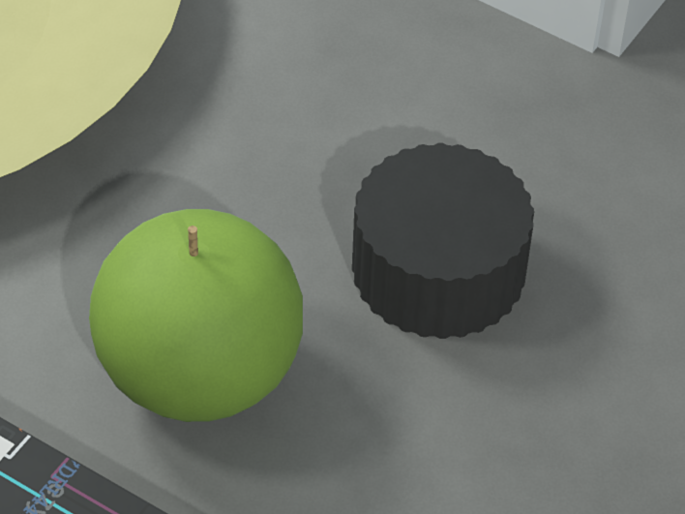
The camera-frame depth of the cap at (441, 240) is 23.7 inches.
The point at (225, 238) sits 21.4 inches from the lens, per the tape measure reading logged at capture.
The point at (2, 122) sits 24.6 inches from the camera.
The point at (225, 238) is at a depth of 21.4 inches.
